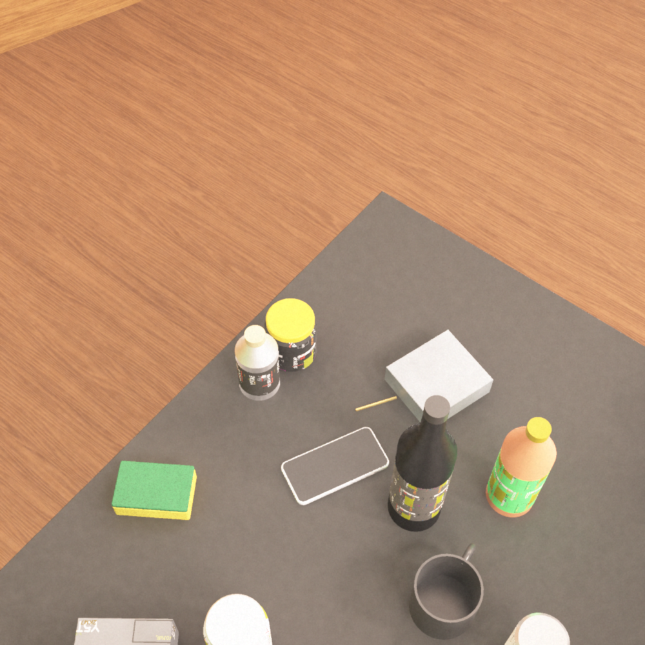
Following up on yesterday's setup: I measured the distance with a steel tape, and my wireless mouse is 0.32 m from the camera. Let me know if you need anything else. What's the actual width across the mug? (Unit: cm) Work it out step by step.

Distance ≈ 120.7 cm
Edge pixels: (409, 601), (482, 587)
Size in the image = √((482 - 409)² + (601 - 587)²) = 74 px
Focal length ≈ 940 px
Real size = distance · size in the image / focal length = 120.7 · 74 / 940 = 9.5 cm
